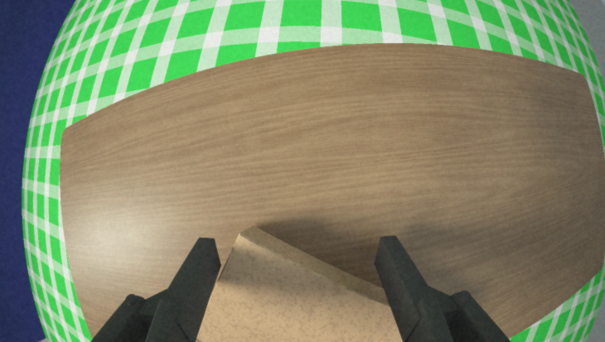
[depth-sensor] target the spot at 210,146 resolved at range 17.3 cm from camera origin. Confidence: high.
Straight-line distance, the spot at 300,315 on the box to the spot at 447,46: 24.5 cm.
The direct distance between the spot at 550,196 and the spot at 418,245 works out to 17.2 cm.
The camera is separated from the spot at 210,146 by 17.3 cm.
